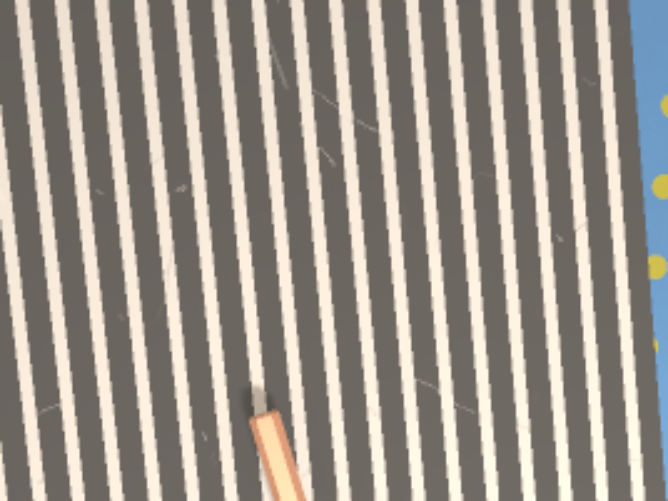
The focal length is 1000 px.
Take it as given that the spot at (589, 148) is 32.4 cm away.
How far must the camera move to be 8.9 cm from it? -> 23.5 cm.
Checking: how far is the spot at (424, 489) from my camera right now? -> 31.9 cm.
